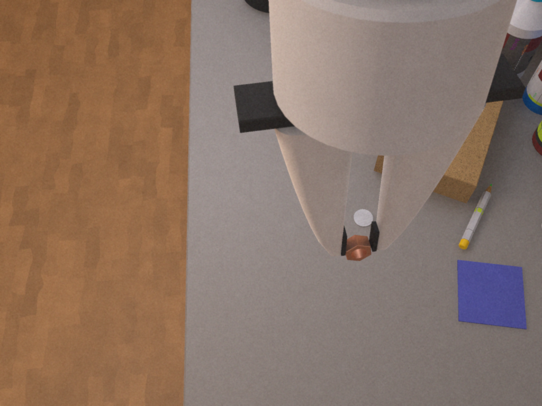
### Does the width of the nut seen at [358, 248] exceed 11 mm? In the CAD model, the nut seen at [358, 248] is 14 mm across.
yes

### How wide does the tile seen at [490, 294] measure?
79 mm

